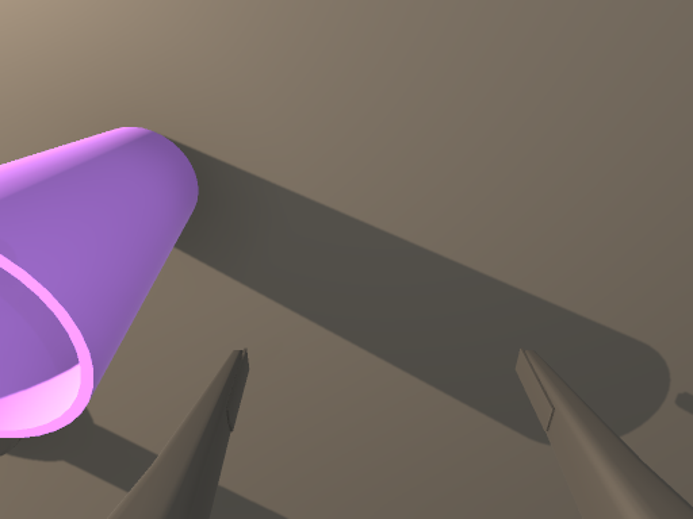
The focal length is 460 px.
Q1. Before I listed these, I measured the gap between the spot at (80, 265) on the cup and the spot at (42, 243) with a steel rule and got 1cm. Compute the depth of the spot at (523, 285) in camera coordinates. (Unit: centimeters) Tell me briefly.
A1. 22.9cm.

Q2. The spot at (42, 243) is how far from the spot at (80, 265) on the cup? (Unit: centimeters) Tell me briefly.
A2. Based on your figure, 1cm.

